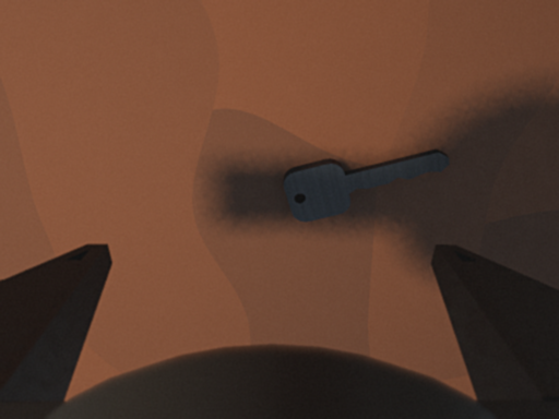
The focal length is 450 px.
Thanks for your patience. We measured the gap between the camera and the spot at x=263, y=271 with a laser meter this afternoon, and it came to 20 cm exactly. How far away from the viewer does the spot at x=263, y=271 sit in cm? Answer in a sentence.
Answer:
The camera sees the spot at x=263, y=271 at a depth of 20 cm.
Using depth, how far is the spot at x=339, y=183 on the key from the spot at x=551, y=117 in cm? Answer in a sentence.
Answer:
The segment joining the spot at x=339, y=183 on the key and the spot at x=551, y=117 has a length of 8 cm.
